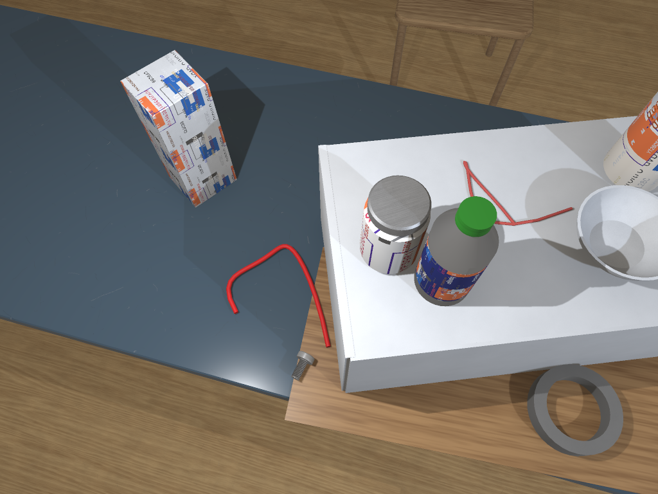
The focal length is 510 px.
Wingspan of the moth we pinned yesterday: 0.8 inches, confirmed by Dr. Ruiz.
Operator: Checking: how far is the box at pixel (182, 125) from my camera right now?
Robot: The depth is 24.7 inches.
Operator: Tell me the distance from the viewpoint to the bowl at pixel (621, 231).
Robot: I'd say 21.5 inches.
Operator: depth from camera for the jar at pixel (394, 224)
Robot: Close to 17.3 inches.
